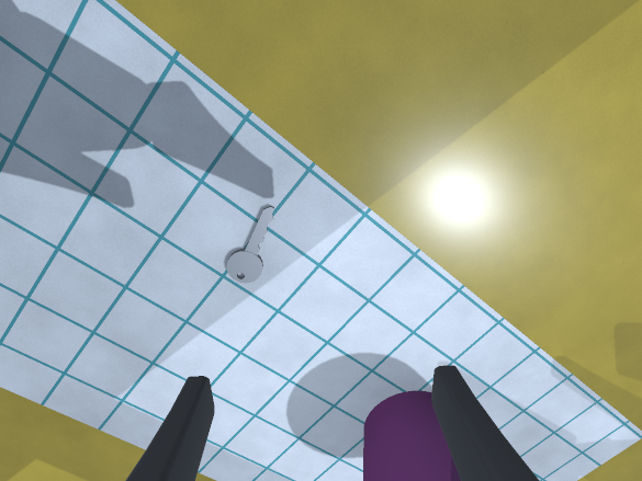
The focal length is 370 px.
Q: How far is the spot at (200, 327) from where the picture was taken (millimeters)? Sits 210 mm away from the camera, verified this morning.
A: 210 mm
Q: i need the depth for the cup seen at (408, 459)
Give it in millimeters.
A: 191 mm
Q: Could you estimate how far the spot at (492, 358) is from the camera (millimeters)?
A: 235 mm
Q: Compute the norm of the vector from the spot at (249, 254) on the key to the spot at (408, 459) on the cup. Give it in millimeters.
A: 135 mm
